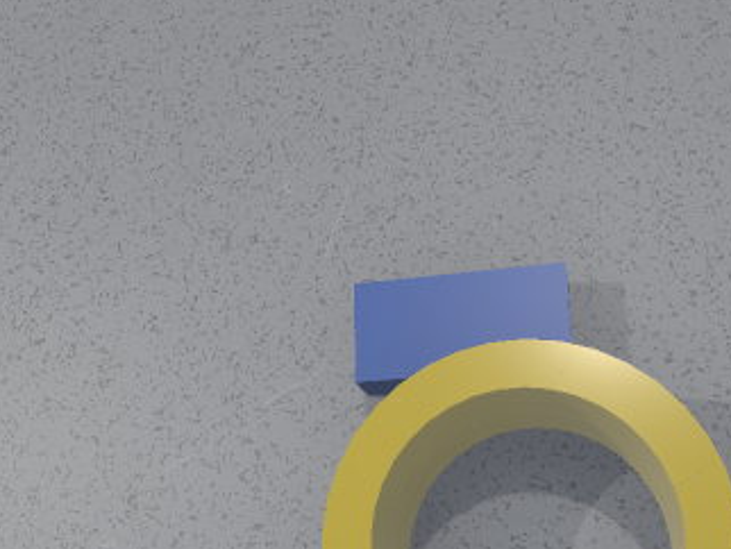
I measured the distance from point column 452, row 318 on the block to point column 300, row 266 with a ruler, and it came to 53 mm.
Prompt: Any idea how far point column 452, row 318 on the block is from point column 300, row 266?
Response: That's given as 53 mm.

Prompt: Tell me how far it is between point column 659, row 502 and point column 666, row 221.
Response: It comes to 74 mm.

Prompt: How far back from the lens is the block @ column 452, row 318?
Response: 230 mm.

